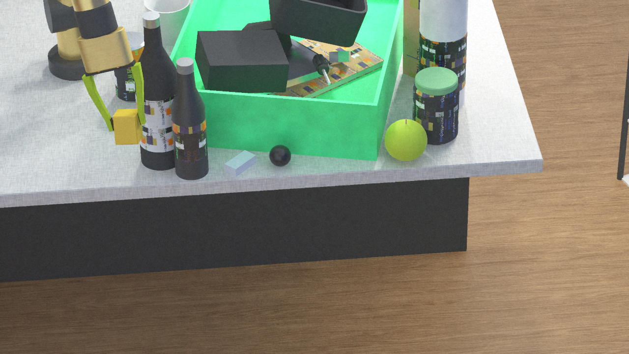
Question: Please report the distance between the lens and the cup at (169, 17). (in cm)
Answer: About 370 cm.

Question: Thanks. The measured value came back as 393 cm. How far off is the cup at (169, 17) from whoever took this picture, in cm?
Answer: 393 cm.

